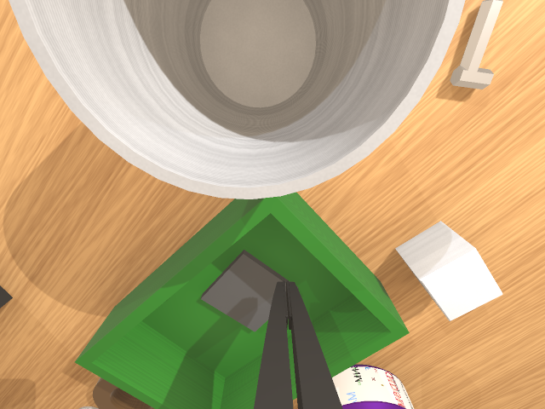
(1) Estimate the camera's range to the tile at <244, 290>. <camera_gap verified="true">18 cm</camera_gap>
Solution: 18 cm.
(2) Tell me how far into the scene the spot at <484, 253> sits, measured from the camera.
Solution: Around 17.9 cm.
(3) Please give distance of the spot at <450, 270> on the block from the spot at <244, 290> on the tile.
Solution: Around 11.9 cm.
